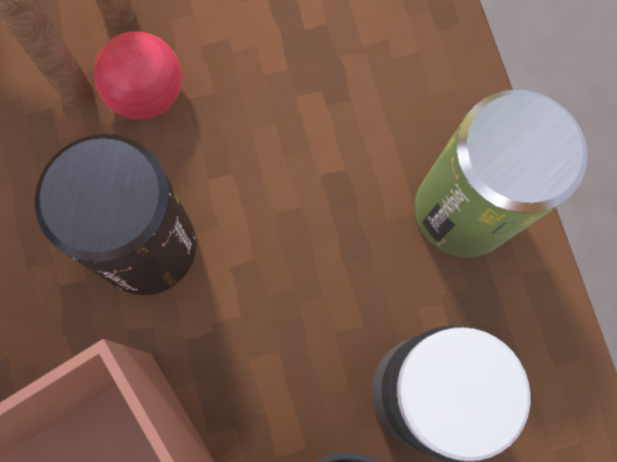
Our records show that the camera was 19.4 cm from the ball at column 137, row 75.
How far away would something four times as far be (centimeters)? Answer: 77.6
